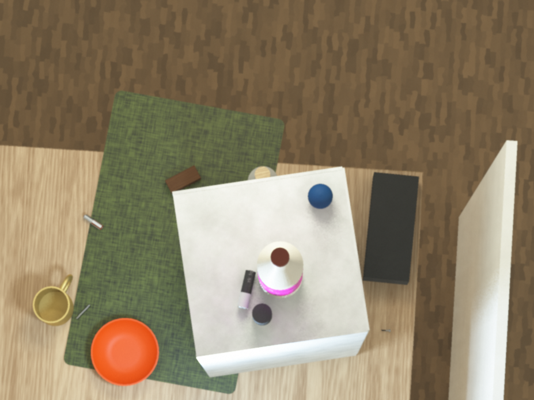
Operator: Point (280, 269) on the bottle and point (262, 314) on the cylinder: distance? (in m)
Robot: 0.21 metres
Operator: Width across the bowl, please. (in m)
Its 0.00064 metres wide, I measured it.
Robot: 0.00064 metres can't be right. It looks like about 0.13 metres.
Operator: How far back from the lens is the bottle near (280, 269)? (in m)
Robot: 3.35 metres
